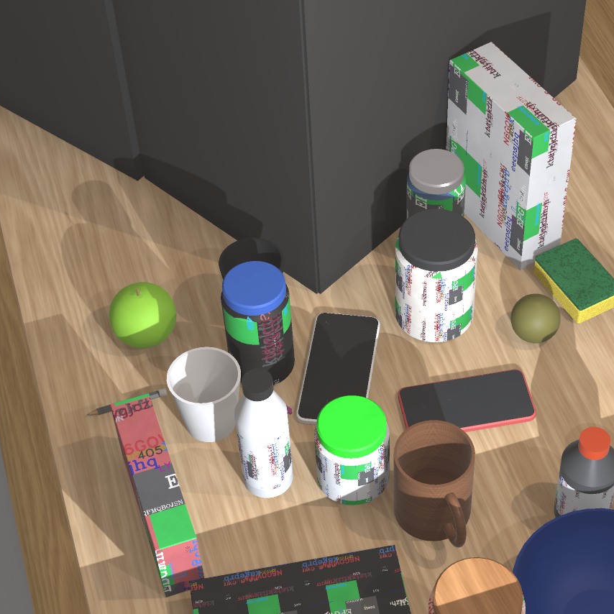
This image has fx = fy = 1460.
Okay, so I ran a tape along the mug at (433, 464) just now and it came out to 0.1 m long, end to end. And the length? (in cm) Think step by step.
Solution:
True size ≈ 10.0 cm, as given
There's nothing to calculate: the length is 10.0 cm.
